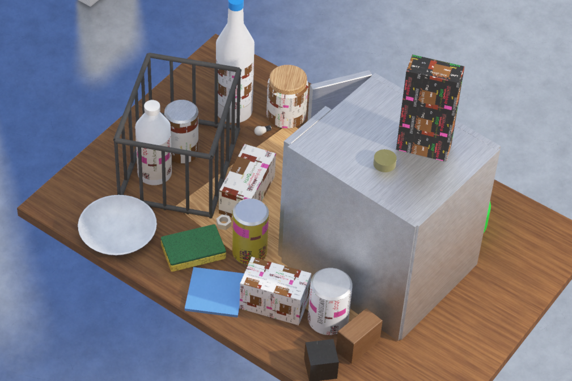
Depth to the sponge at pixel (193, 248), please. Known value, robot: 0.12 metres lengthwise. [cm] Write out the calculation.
Actual span = 12.0 cm (your figure)
Endpoints: (164, 254), (221, 240)
Apparent span = √((221 - 164)² + (254 - 240)²) = 59 px
Focal length ≈ 1540 px
Distance from the camera = focal length · actual span / apparent span = 1540 · 12.0 / 59 = 313.2 cm
